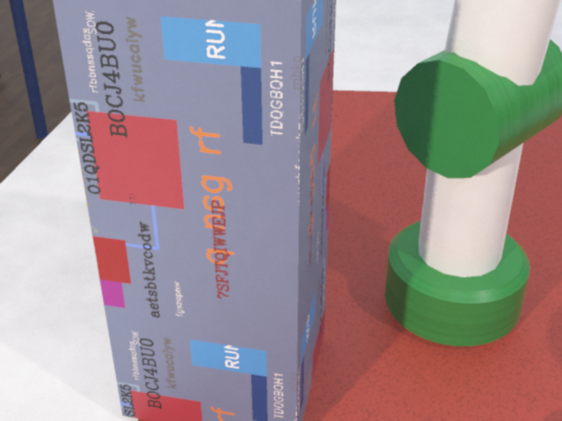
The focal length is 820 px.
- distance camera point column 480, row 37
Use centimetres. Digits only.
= 31.9
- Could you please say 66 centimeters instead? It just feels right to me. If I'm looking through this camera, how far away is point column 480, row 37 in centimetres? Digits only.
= 31.9
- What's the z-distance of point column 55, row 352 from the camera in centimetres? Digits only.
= 39.9
